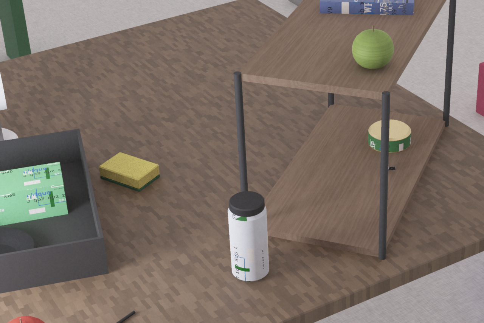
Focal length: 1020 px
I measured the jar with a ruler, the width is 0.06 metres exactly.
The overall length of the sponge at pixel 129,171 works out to 0.1 metres.
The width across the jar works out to 0.06 metres.
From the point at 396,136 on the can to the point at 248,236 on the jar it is 0.47 metres.
